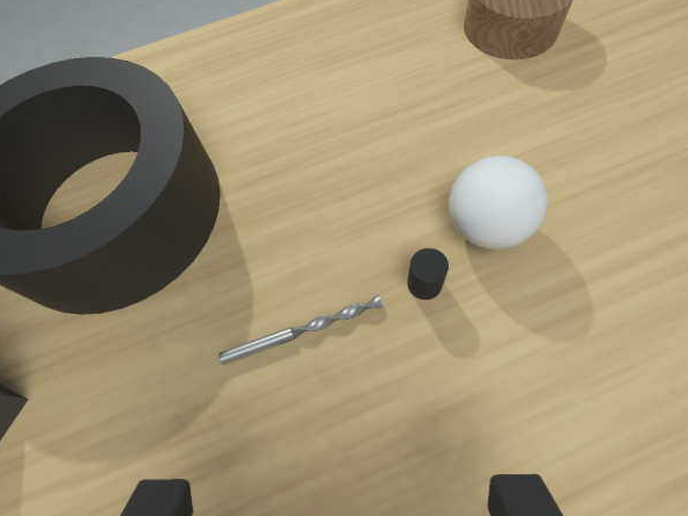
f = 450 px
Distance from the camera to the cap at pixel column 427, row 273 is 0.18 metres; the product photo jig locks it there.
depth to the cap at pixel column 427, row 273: 0.18 metres
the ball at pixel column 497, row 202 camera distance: 0.173 metres
